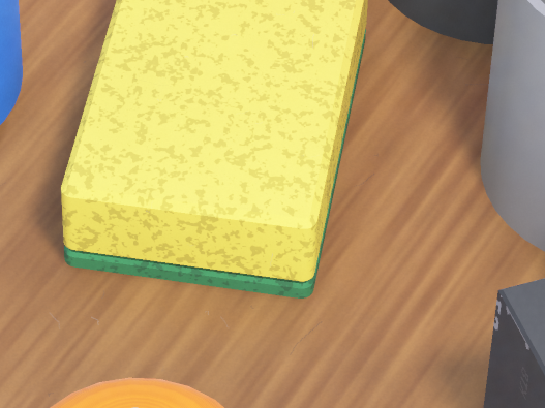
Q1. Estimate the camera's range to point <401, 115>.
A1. Somewhere near 80.7 cm.

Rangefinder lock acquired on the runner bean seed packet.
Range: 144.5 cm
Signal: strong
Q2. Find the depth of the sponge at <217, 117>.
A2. Somewhere near 76.1 cm.

